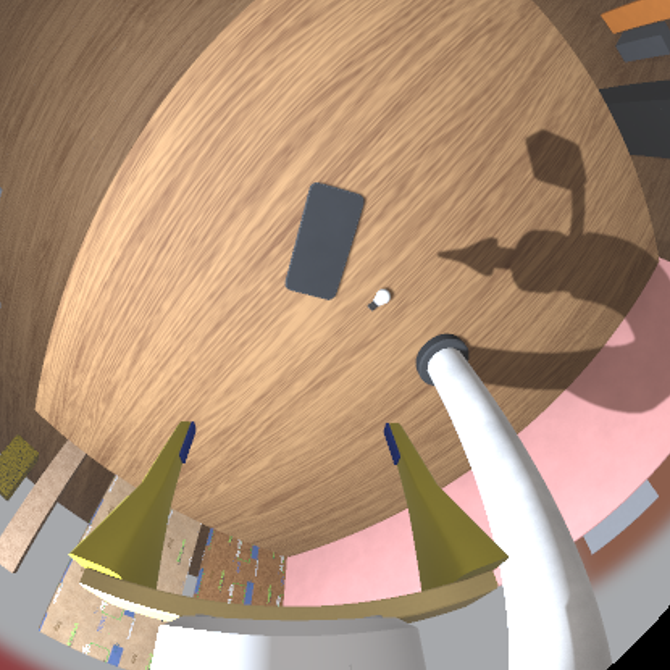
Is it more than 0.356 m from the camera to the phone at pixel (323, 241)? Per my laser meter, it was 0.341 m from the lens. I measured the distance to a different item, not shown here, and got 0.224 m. No.
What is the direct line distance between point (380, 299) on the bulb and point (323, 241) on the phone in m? 0.099
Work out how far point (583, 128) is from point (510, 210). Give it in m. 0.221
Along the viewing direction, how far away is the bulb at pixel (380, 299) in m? 0.372
